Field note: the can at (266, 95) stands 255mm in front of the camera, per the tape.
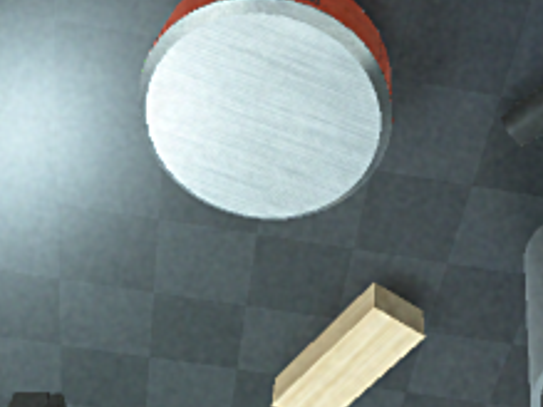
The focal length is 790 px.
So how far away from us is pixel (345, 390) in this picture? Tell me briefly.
It's 361mm away.
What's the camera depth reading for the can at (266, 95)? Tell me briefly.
The depth is 255mm.
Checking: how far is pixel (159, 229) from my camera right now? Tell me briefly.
337mm.
